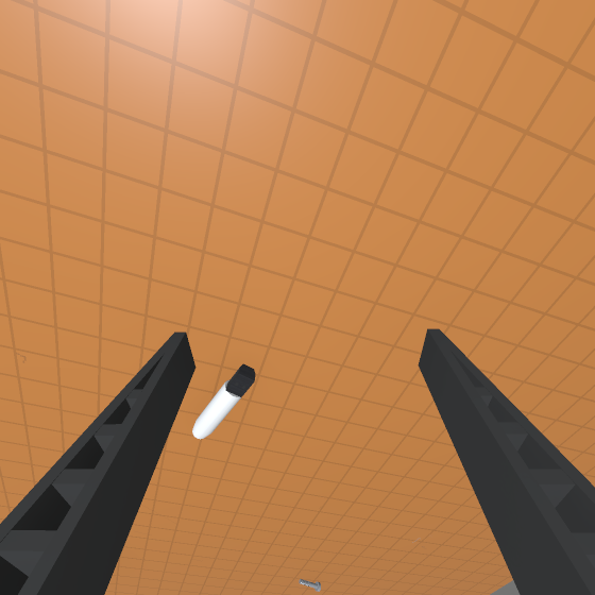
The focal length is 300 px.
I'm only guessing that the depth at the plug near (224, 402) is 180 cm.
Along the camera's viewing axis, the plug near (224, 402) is 13 cm out.
